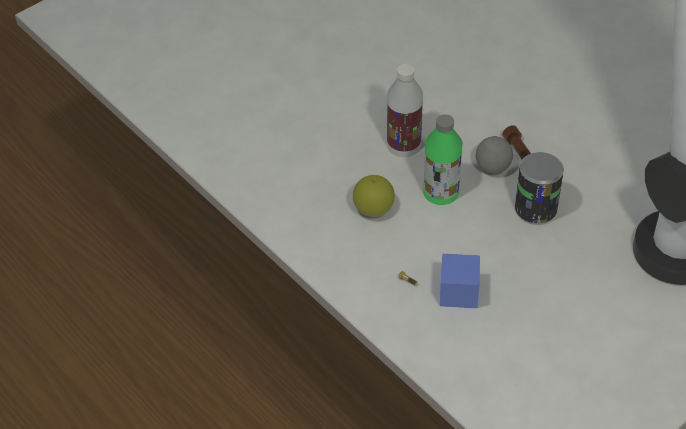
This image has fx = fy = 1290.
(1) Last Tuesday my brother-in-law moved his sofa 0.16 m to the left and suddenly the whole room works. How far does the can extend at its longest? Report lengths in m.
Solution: 0.13 m
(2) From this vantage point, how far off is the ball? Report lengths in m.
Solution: 2.27 m
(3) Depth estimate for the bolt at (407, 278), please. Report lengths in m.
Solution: 2.16 m
